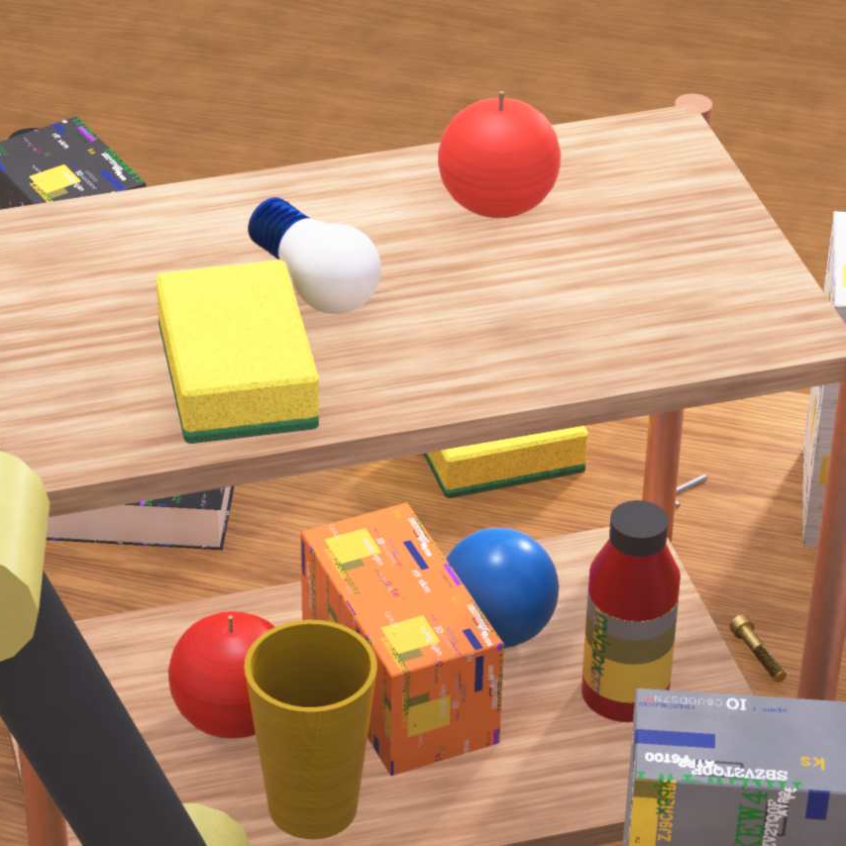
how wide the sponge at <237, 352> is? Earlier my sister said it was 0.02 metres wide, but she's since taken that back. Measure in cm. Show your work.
Depth ≈ 124.3 cm
Opposite edges: (167, 359), (308, 342)
Apparent size = √((308 − 167)² + (359 − 342)²) = 142 px
Focal length ≈ 2760 px
Actual size = depth × apparent size ÷ focal length = 124.3 × 142 ÷ 2760 = 6.4 cm
